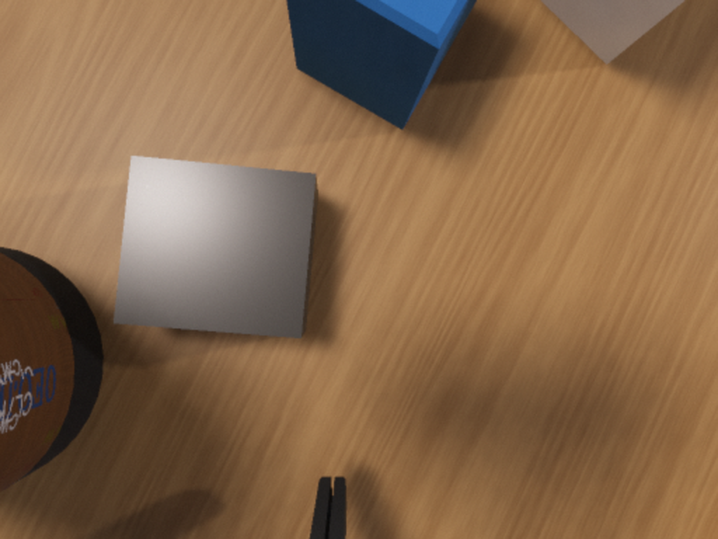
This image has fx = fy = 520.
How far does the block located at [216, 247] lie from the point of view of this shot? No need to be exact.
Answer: Approximately 11 centimetres.
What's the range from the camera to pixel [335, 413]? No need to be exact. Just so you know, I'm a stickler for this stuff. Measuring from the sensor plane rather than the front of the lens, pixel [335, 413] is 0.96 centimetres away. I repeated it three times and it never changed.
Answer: That 0.96 centimetres doesn't fit this picture. I'd estimate 13 centimetres.
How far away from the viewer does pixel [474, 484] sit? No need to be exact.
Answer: Approximately 13 centimetres.
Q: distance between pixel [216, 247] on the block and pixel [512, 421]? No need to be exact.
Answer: Approximately 9 centimetres.
